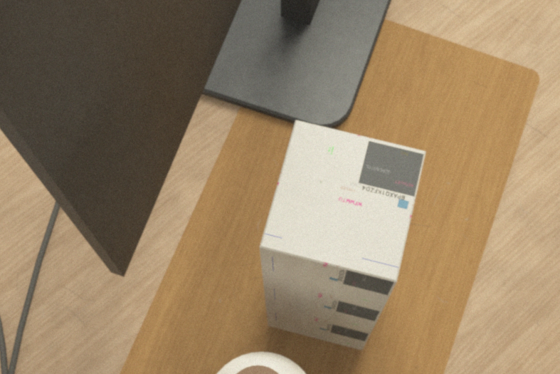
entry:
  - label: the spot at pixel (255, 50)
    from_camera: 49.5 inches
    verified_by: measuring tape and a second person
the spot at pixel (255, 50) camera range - 49.5 inches
